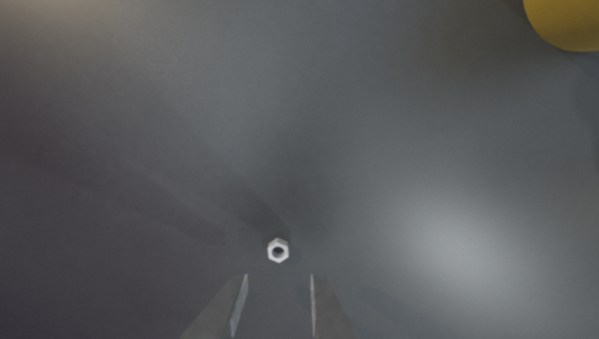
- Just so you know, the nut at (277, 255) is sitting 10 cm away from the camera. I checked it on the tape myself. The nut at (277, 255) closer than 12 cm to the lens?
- yep
